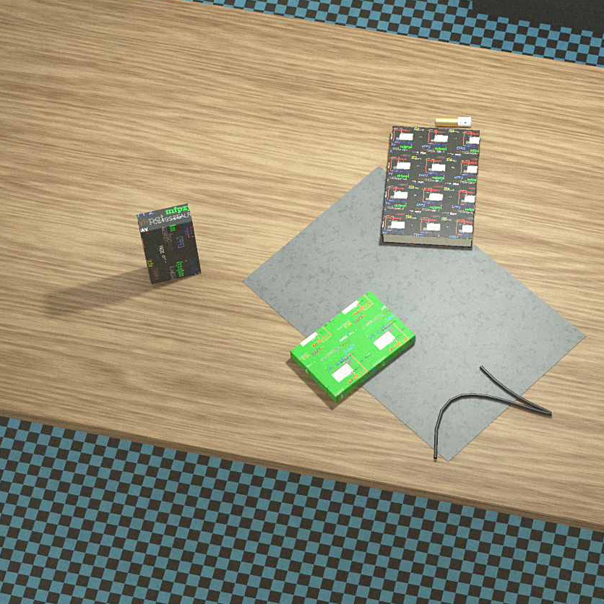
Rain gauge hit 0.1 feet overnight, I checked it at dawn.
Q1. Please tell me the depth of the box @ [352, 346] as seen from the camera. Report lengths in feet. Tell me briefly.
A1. Estimated at 13.7 feet.

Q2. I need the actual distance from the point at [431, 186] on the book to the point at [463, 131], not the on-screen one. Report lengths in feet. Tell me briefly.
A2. About 0.4 feet apart.

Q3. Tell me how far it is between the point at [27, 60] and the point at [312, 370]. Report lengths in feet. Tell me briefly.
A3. About 2.9 feet apart.

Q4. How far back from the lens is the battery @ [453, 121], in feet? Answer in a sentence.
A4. I'd say 14.5 feet.

